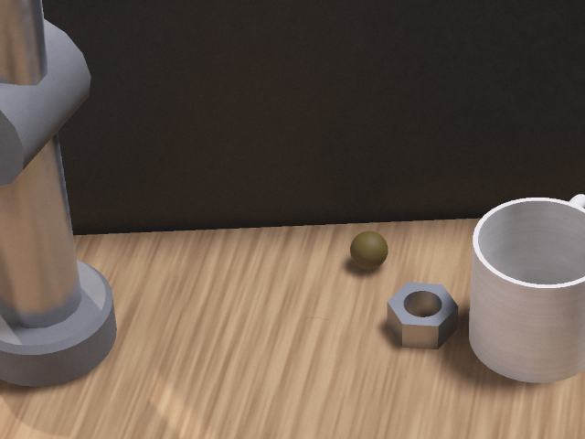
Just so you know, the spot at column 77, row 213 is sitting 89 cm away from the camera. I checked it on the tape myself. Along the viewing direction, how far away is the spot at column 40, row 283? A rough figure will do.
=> approx. 79 cm
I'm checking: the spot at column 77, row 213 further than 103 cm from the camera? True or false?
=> false
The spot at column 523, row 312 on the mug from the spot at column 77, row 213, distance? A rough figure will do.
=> approx. 24 cm
